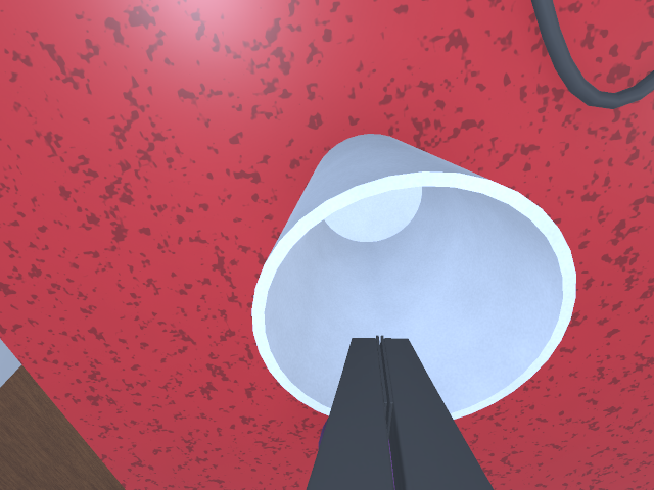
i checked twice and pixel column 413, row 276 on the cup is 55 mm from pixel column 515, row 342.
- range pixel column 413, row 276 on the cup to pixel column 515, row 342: 55 mm
